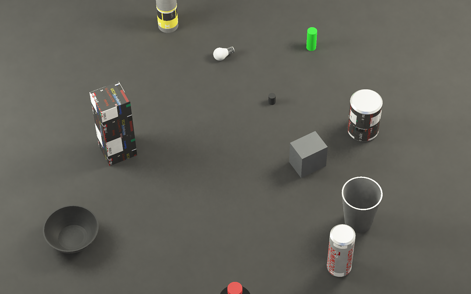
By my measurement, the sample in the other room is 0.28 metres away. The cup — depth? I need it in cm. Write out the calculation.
Real size ≈ 12.6 cm
Edges: (362, 176), (362, 232)
Apparent size = 232 − 176 = 56 px
Focal length ≈ 1180 px
Depth = focal length × real size / apparent size = 1180 × 12.6 / 56 = 265.5 cm
